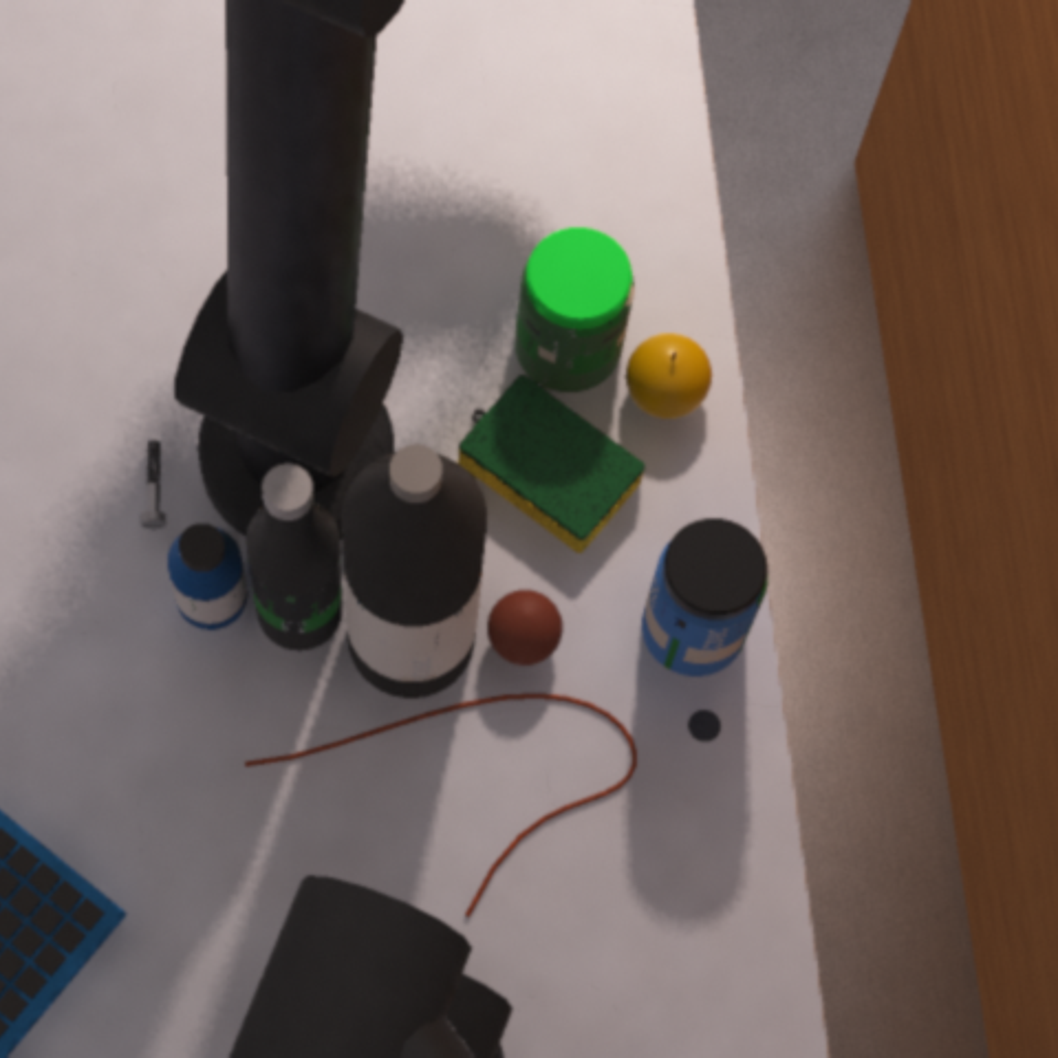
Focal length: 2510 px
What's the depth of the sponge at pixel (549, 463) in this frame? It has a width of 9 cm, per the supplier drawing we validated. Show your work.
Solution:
True span = 9.0 cm (given)
Opposite edges: (518, 505), (583, 419)
Span in pixels = sqrt((583 - 518)**2 + (505 - 419)**2) = 108 px
Depth = focal length * true span / span in pixels = 2510 * 9.0 / 108 = 209.2 cm
